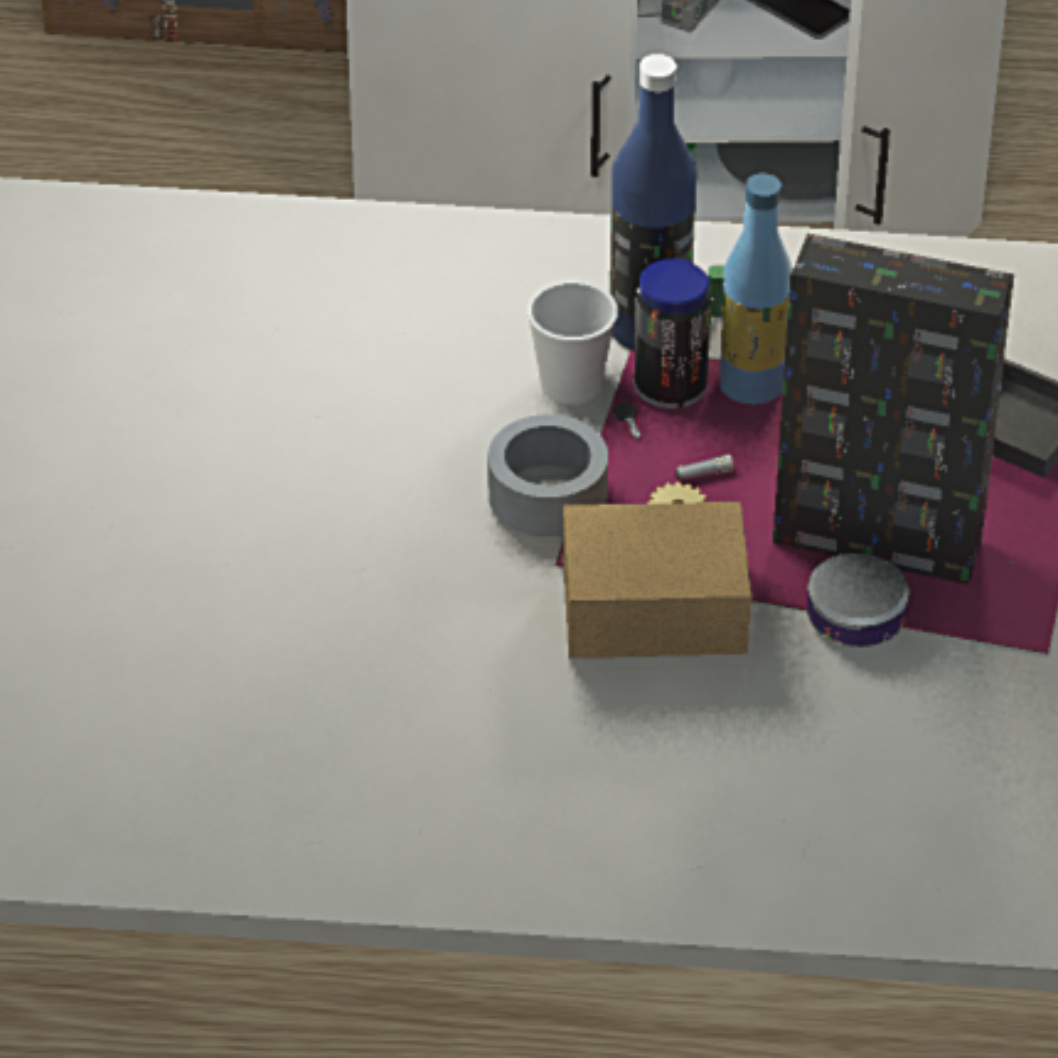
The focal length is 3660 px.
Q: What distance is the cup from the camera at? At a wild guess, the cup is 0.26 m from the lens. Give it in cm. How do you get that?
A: True size ≈ 10.9 cm
Endpoints: (554, 399), (578, 281)
Apparent size = √((578 - 554)² + (399 - 281)²) = 120 px
Depth = focal length · true size / apparent size = 3660 · 10.9 / 120 = 332.4 cm
